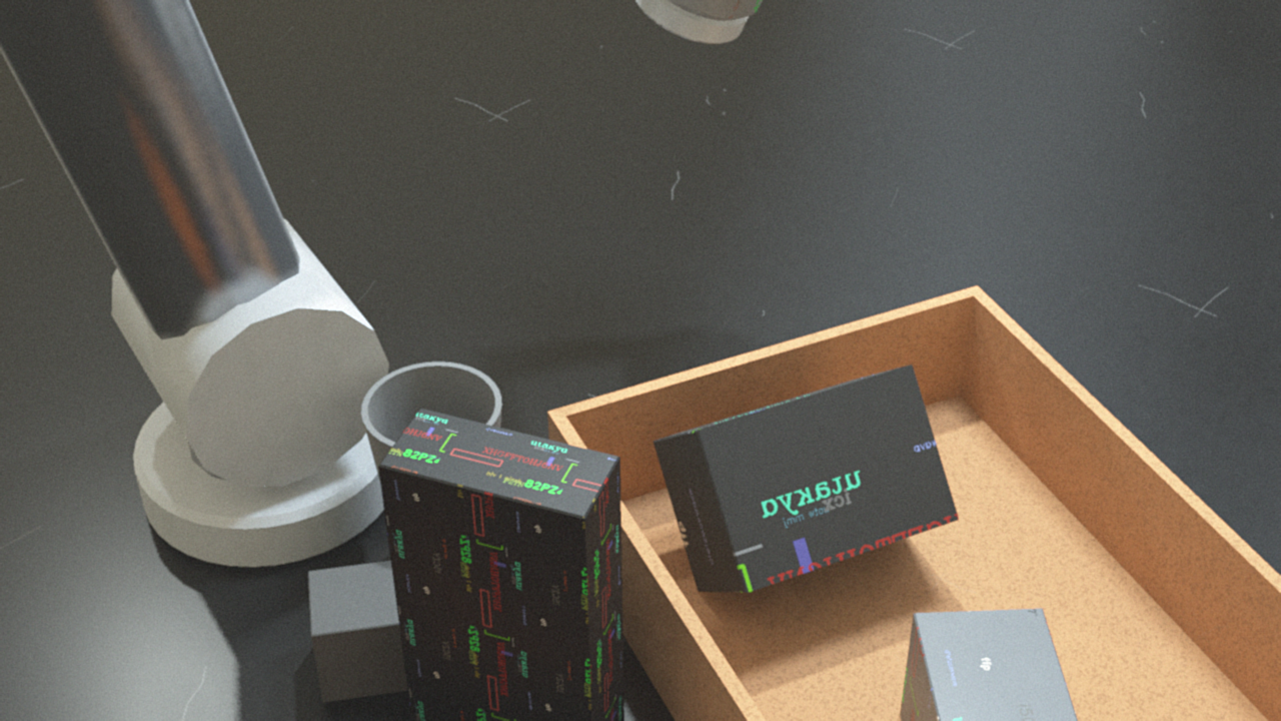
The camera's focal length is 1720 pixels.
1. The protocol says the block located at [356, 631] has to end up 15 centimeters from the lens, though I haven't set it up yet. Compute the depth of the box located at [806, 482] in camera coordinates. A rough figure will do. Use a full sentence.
Relative to the camera, the box located at [806, 482] sits at a depth of 83 centimeters.
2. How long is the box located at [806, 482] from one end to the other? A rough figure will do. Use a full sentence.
The true length of the box located at [806, 482], not its pixel size, is 13 centimeters.
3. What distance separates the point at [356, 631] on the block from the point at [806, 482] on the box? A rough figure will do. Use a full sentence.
A string stretched from the point at [356, 631] on the block to the point at [806, 482] on the box would measure 22 centimeters.
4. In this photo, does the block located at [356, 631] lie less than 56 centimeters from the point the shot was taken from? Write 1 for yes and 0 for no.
0
